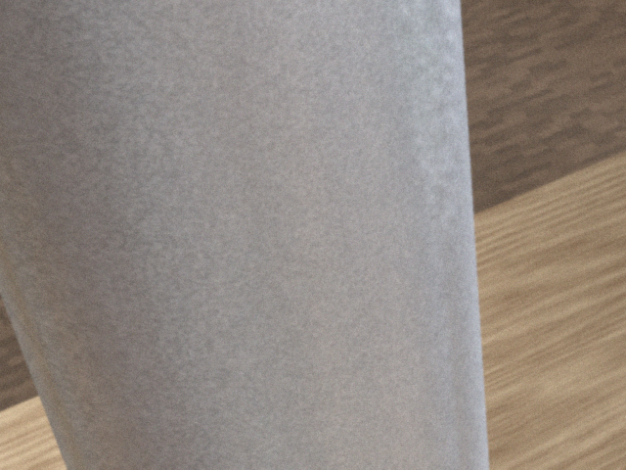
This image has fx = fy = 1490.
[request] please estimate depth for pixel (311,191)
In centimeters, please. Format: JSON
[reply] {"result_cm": 20.6}
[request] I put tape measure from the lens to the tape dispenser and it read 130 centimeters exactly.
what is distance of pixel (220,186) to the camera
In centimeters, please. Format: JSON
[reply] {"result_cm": 20}
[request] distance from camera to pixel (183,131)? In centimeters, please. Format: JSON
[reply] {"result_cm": 19.3}
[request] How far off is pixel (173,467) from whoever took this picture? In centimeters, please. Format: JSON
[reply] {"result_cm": 24.3}
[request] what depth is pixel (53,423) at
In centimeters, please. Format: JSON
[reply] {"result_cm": 27}
